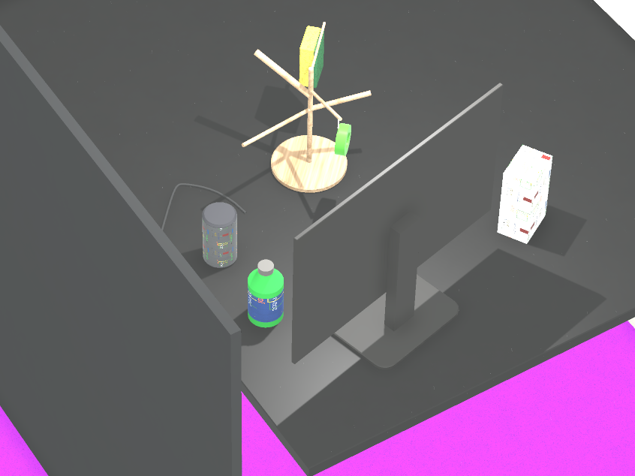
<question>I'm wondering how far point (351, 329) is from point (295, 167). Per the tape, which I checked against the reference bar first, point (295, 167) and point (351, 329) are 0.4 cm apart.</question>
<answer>Roughly 0.4 metres. The 0.4 cm figure must have the wrong number or unit.</answer>
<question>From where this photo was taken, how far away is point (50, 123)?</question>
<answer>approx. 4.5 metres</answer>
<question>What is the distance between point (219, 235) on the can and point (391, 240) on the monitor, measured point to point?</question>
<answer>approx. 0.4 metres</answer>
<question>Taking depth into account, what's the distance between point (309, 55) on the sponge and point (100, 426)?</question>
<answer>approx. 0.8 metres</answer>
